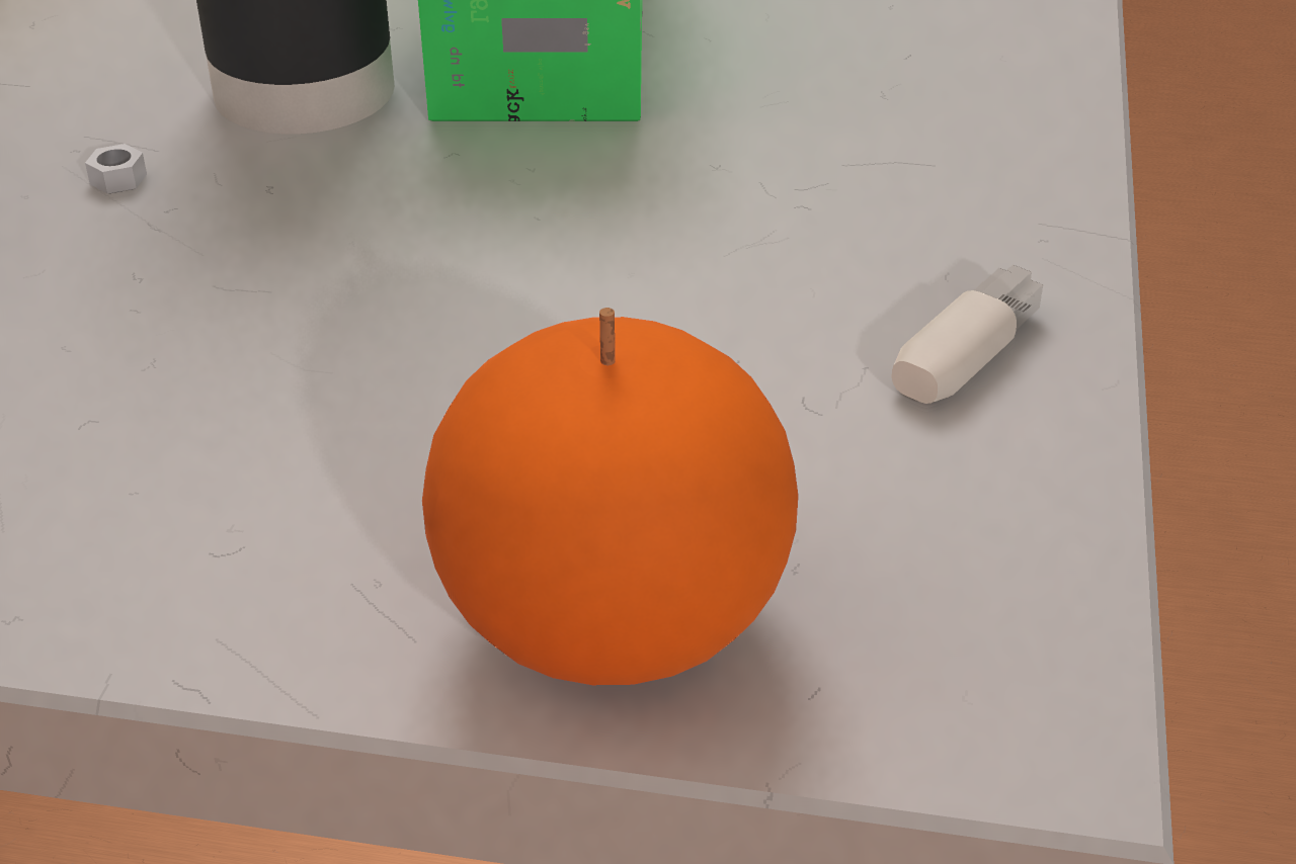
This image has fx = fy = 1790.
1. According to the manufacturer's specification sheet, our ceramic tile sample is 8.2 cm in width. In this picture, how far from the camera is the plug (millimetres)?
396 mm.
